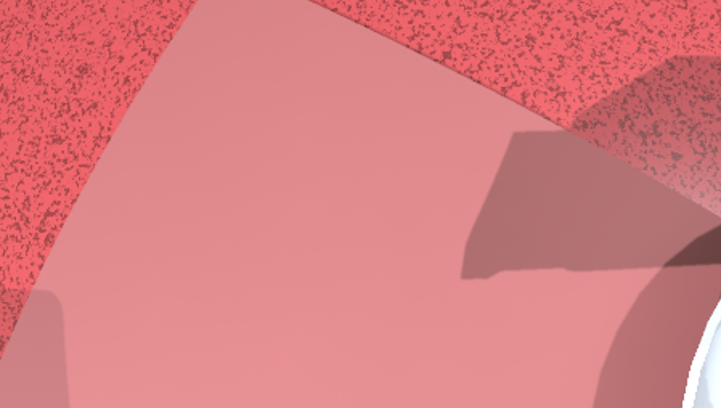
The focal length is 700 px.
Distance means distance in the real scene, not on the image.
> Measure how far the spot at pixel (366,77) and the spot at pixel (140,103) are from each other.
~8.2 cm
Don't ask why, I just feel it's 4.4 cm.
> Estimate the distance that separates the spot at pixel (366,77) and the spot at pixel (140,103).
~8.2 cm
